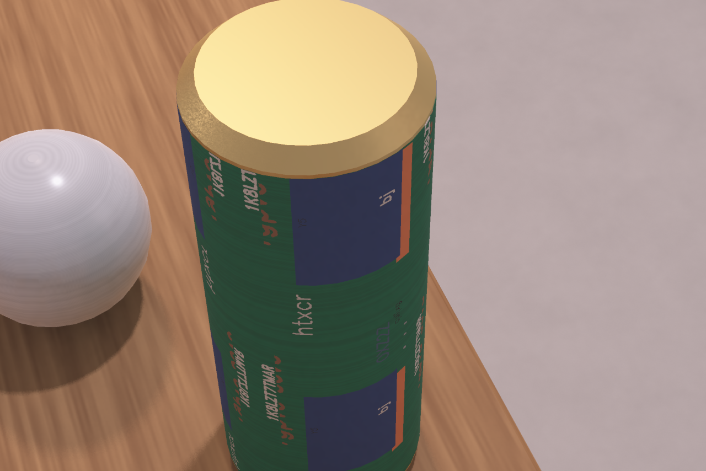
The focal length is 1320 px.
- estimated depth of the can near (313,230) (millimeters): 263
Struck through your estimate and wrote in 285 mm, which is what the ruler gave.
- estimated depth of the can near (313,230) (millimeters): 285
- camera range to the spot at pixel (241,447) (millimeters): 368
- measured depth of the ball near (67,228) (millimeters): 383
